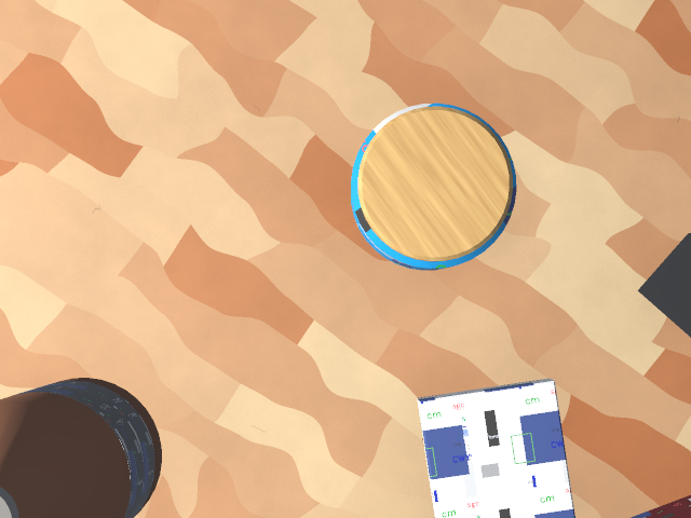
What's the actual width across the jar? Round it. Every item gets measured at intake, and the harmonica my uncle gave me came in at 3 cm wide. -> About 8 cm across.
